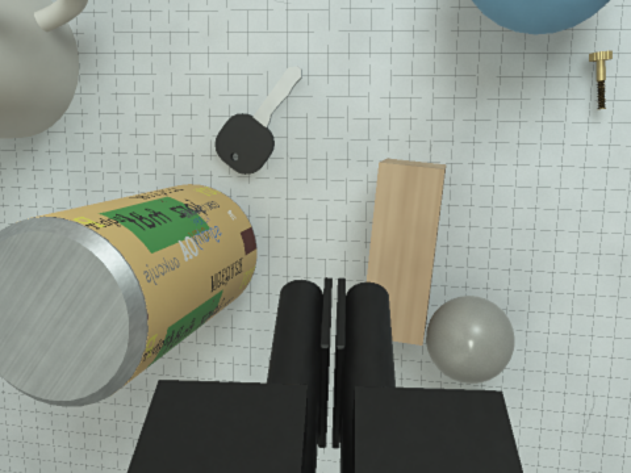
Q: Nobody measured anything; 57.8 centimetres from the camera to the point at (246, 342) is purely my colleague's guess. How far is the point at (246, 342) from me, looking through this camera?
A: 33.1 centimetres
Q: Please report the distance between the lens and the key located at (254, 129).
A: 30.6 centimetres
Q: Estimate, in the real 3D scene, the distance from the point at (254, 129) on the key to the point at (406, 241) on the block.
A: 9.5 centimetres
